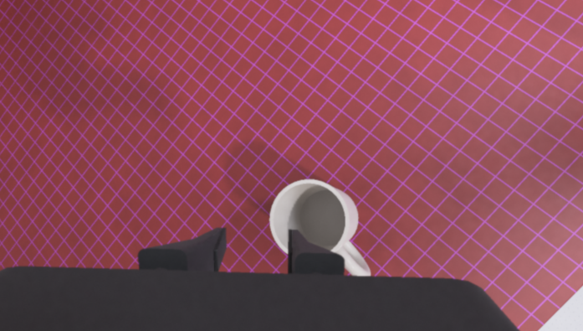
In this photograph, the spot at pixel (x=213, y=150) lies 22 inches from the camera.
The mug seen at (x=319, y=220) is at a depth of 20 inches.
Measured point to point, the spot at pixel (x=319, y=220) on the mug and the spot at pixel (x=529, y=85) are 13 inches apart.
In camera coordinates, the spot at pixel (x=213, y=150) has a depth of 22 inches.
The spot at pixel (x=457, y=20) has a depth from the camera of 19 inches.
